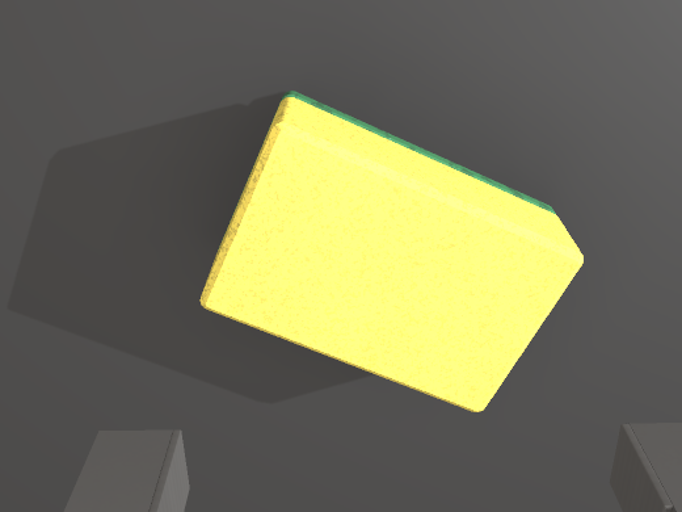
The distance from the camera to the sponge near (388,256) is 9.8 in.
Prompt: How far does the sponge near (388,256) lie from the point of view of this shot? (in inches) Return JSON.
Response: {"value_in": 9.8}

